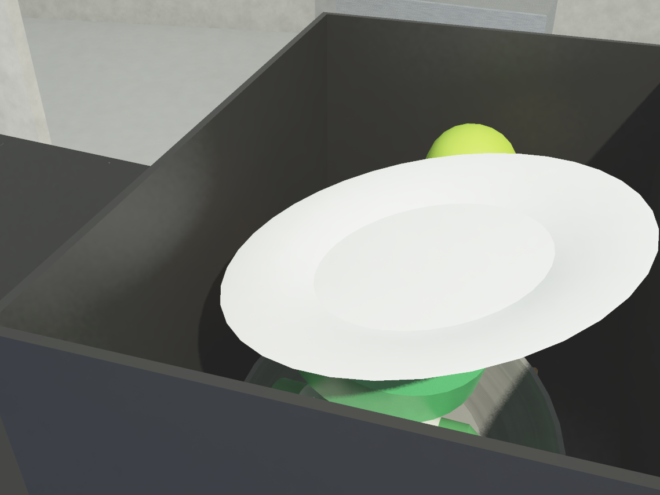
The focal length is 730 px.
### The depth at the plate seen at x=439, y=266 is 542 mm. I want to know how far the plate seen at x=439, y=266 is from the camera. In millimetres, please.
542 mm

